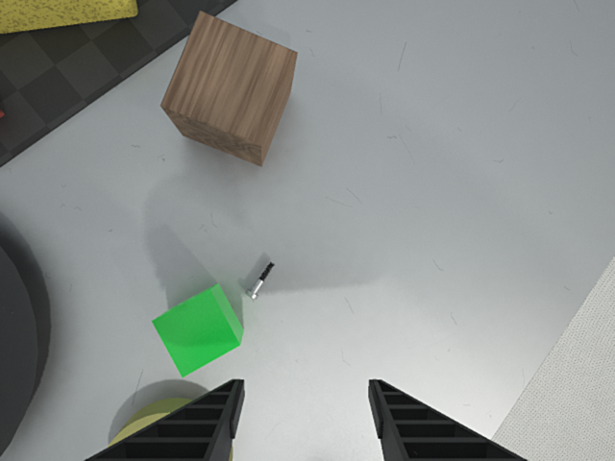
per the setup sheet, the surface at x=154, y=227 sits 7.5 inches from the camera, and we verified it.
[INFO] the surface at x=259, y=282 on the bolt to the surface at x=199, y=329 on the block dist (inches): 1.5
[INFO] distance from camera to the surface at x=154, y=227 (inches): 7.5
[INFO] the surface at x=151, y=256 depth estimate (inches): 7.5
